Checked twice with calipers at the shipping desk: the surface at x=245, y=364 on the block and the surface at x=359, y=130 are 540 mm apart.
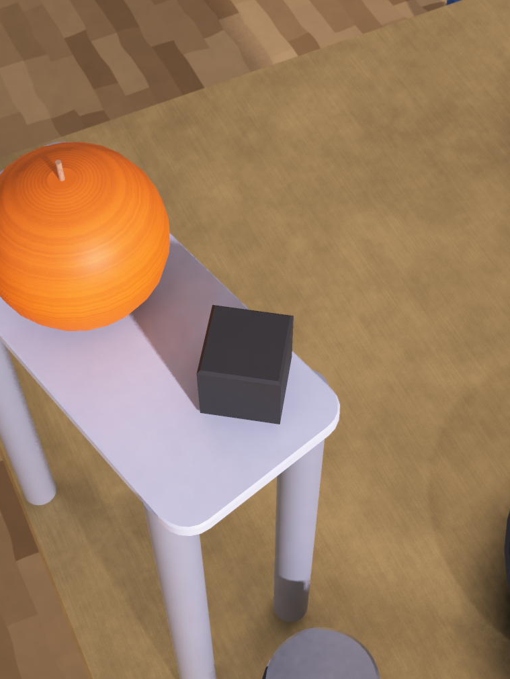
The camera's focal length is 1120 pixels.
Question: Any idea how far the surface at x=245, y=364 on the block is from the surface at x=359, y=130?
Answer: 540 mm

